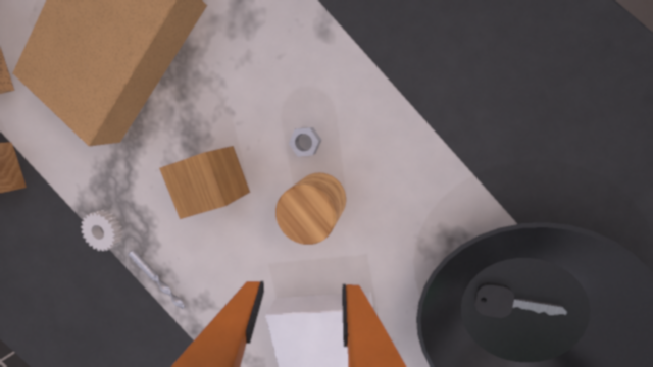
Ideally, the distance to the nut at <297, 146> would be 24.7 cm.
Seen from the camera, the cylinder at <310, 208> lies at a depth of 20.9 cm.
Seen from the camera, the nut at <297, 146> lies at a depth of 24.1 cm.
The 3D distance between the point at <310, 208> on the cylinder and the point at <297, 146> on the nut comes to 5.4 cm.
